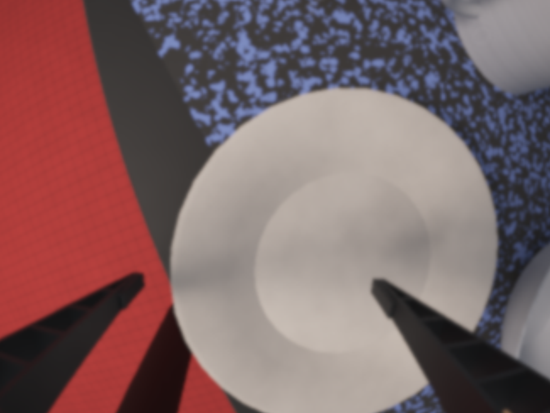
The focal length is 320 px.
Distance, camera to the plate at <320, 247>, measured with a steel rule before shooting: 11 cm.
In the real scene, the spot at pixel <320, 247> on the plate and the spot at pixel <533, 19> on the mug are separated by 12 cm, point to point.
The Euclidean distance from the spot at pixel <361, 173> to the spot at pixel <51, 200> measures 60 cm.
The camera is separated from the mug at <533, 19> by 7 cm.
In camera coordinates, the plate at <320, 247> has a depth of 11 cm.
